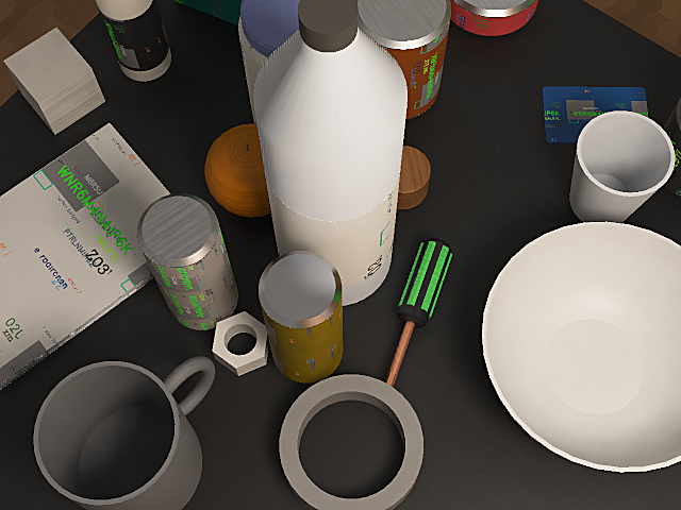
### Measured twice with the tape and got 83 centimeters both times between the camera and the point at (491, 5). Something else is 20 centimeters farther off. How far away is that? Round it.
103 centimeters.

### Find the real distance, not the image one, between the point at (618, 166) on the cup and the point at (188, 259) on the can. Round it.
Around 36 centimeters.

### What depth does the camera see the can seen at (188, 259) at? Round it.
Around 64 centimeters.

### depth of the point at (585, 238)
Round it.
Around 73 centimeters.

